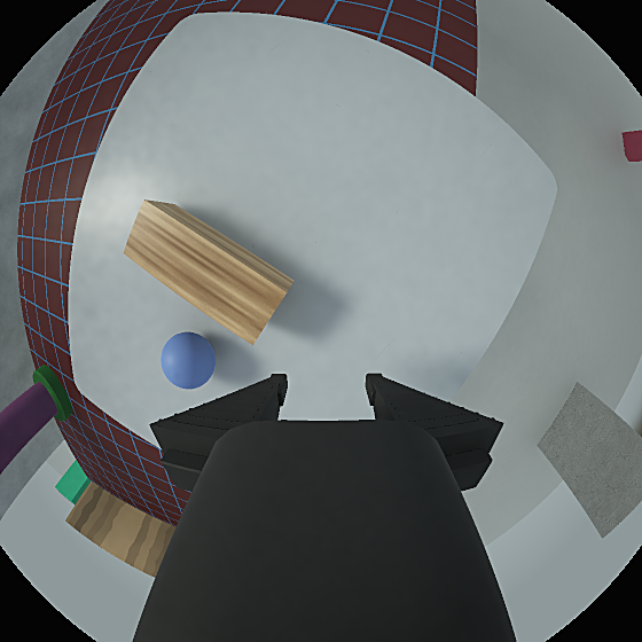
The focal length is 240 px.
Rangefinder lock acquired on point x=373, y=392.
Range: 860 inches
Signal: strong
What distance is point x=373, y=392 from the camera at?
It looks closer to 3.4 inches, so I'd double-check that 860 inches.

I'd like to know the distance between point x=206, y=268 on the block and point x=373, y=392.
3.9 inches

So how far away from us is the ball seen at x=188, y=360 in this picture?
5.3 inches

